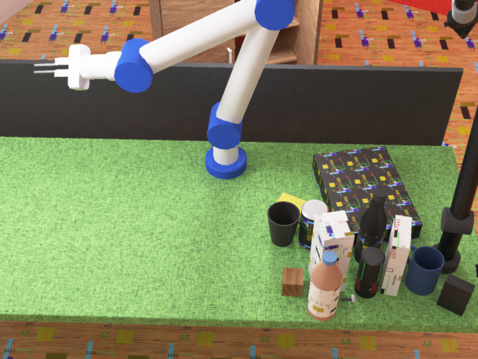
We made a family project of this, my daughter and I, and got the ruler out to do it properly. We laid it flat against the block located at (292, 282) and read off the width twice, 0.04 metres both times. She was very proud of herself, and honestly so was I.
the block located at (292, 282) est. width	0.04 metres
